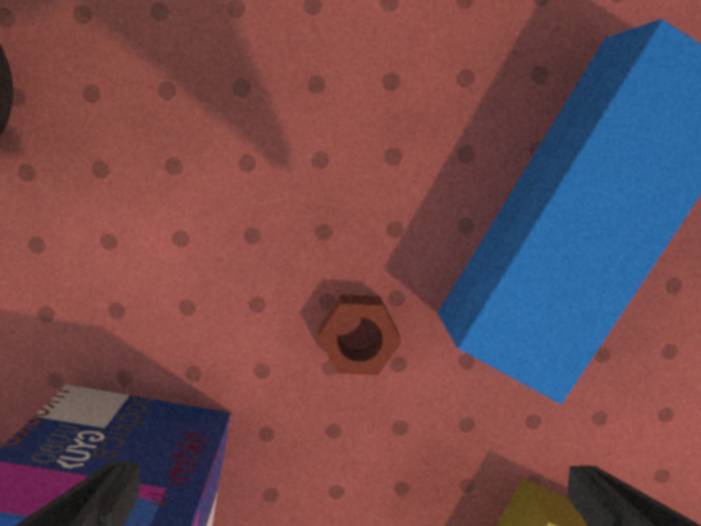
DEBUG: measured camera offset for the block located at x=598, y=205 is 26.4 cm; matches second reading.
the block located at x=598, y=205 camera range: 26.4 cm
